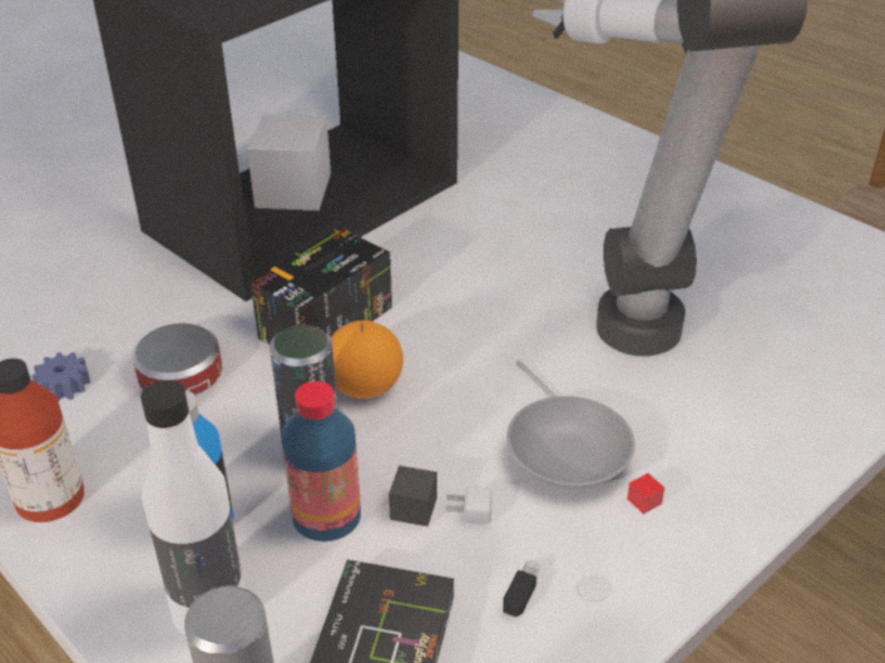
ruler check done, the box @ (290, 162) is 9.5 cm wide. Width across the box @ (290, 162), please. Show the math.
Physical size = 9.5 cm (your figure)
So the width is 9.5 cm.
